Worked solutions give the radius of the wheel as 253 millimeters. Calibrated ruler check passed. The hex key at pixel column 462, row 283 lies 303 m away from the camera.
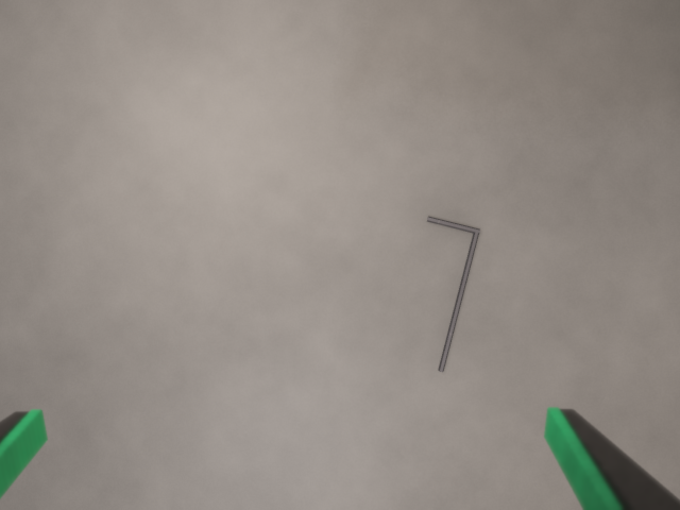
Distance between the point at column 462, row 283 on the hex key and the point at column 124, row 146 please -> Looks like 200 millimeters.
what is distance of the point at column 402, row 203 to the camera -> The depth is 309 millimeters.
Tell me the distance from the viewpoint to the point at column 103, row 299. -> It's 326 millimeters away.
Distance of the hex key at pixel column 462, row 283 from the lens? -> It looks closer to 303 millimeters, so I'd double-check that 303 m.
